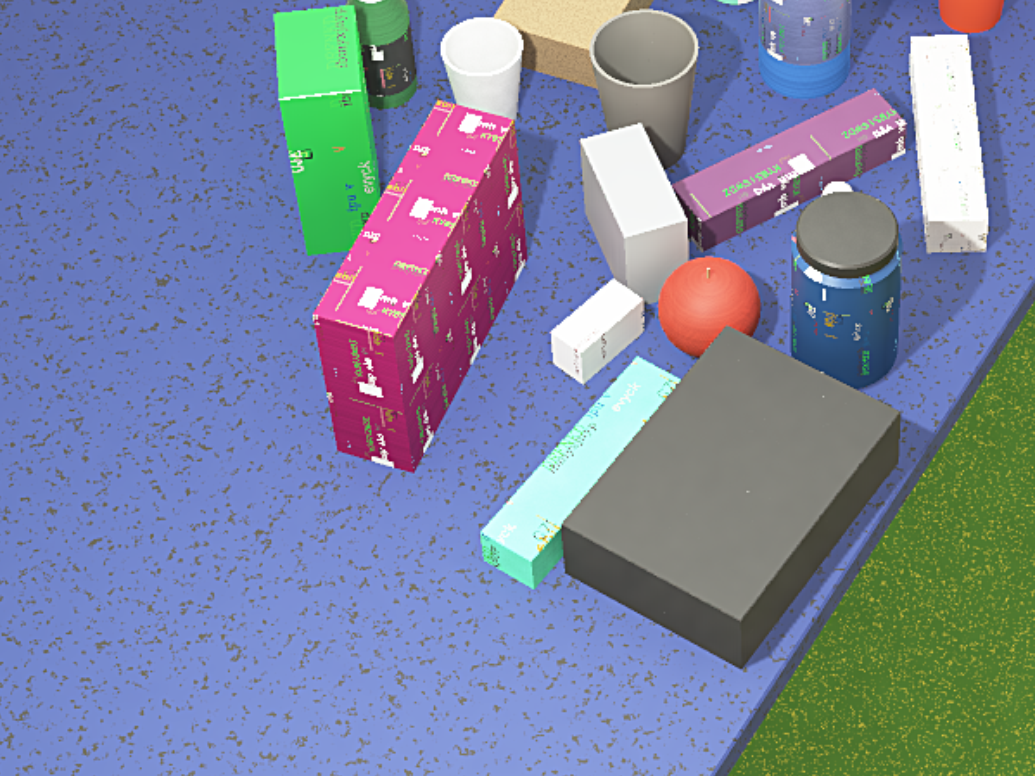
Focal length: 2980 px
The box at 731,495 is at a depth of 7 feet.
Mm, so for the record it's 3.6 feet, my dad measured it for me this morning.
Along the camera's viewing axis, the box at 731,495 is 3.6 feet out.
